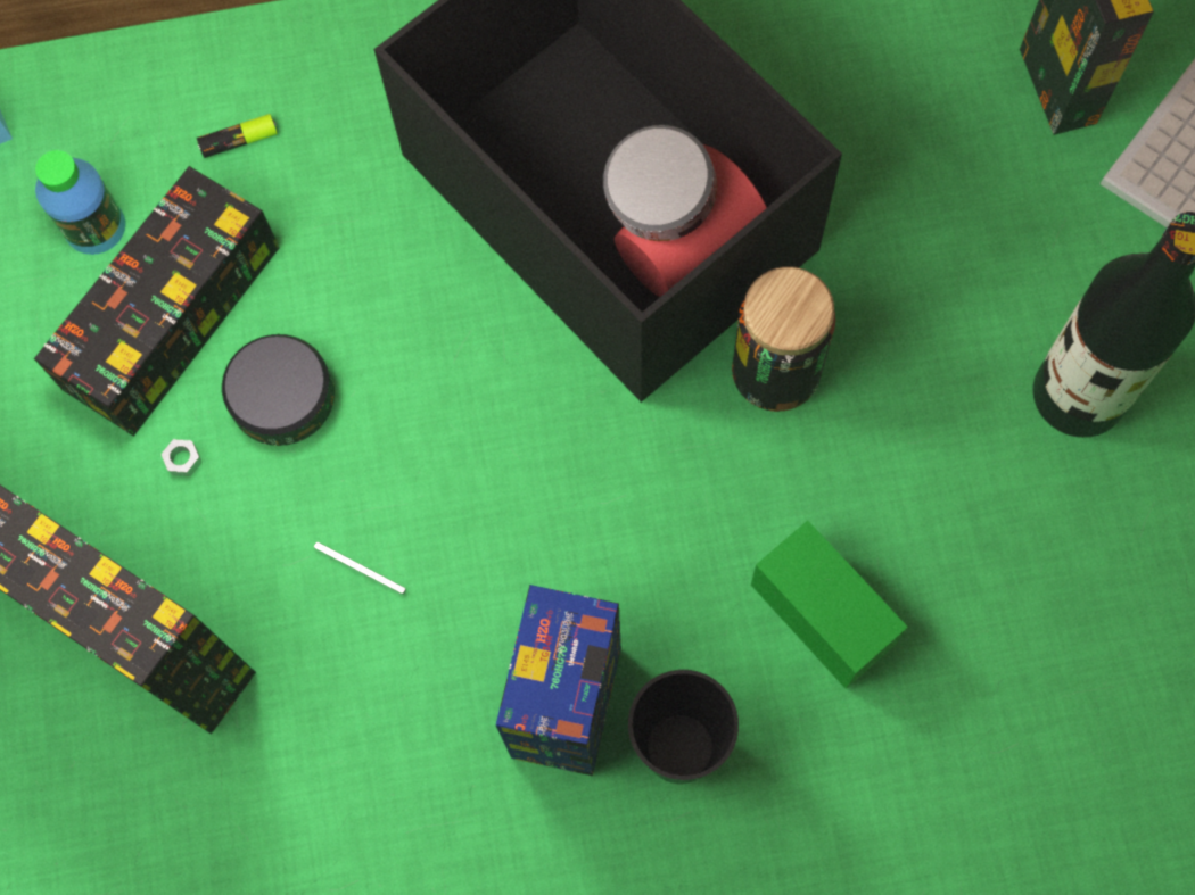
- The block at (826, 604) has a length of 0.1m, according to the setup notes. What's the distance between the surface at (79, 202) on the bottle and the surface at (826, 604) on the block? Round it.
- 0.6m.
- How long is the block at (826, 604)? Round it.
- 0.1m.
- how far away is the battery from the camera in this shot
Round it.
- 1.3m.
